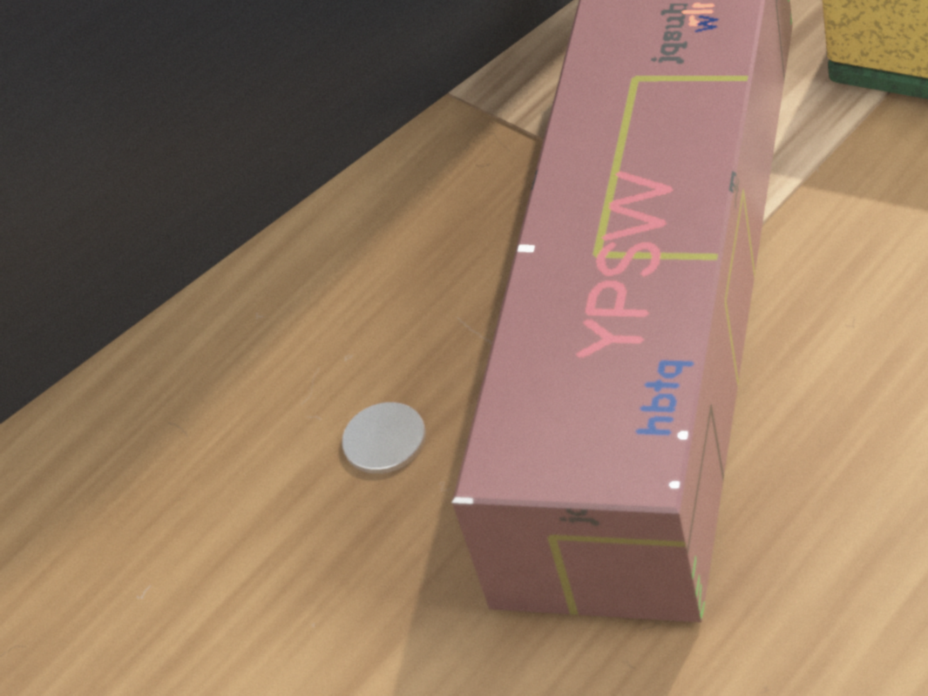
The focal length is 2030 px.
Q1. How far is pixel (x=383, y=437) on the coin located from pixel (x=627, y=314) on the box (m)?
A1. roughly 0.071m

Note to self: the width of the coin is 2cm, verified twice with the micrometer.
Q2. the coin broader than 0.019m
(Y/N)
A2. Y

